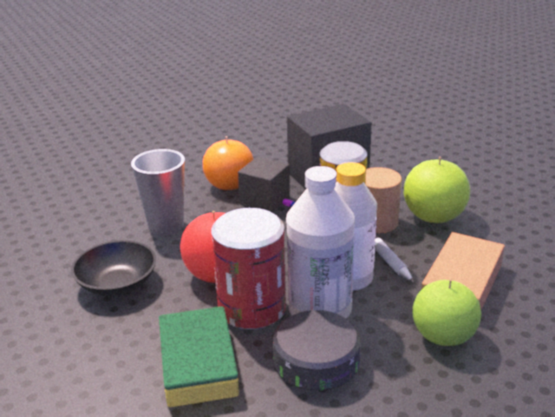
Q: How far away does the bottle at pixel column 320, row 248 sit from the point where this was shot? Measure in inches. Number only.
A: 27.7
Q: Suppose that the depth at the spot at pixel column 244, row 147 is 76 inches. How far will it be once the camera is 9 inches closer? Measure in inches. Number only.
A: 67
